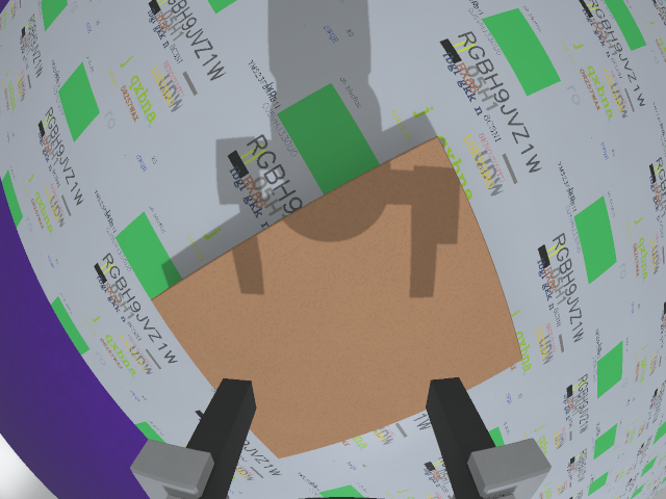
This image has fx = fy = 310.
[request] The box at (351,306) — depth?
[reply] 16.7 centimetres
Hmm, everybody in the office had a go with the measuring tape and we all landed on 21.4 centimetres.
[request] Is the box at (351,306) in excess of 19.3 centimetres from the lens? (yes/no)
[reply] yes
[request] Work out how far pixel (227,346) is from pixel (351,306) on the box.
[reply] 10.5 centimetres
